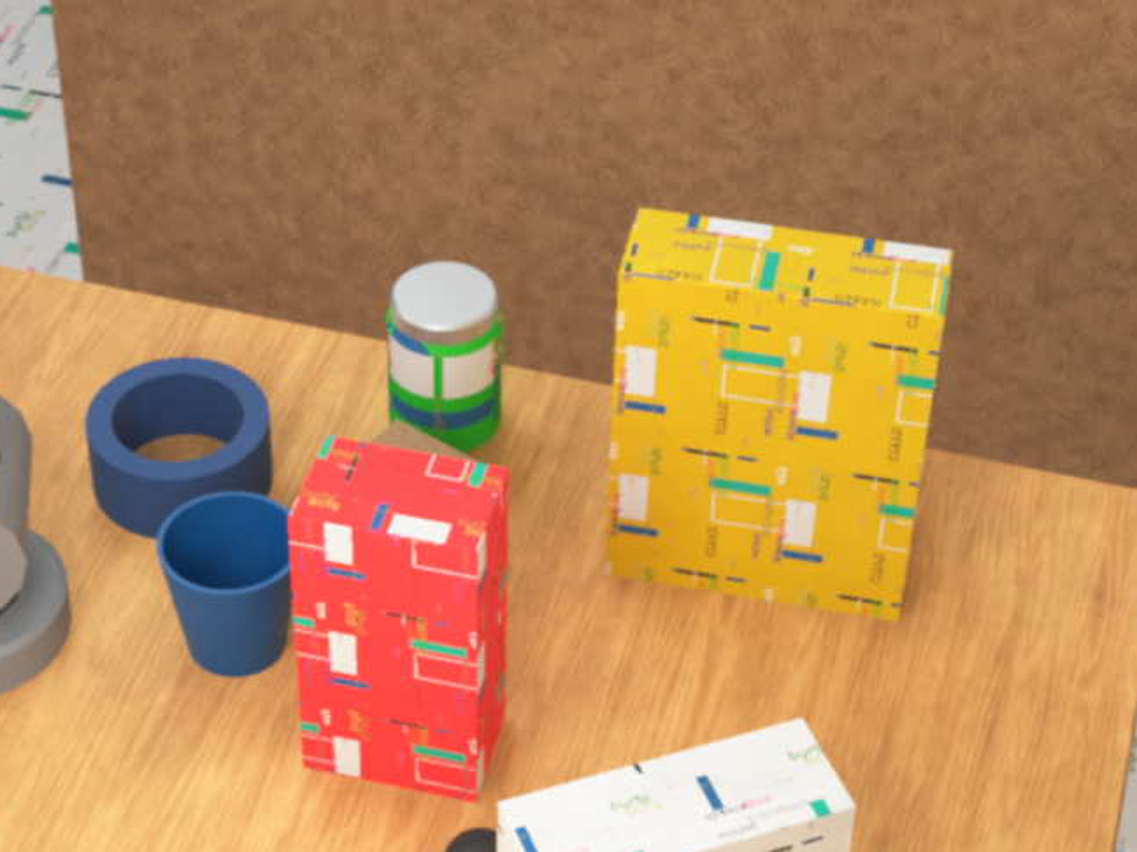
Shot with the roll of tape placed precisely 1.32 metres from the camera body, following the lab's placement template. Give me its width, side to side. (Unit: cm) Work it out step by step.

Depth ≈ 132.0 cm (given)
Edges: (91, 473), (268, 404)
Apparent size = √((268 − 91)² + (473 − 404)²) = 190 px
Focal length ≈ 2790 px
Real size = depth × apparent size ÷ focal length = 132.0 × 190 ÷ 2790 = 9.0 cm
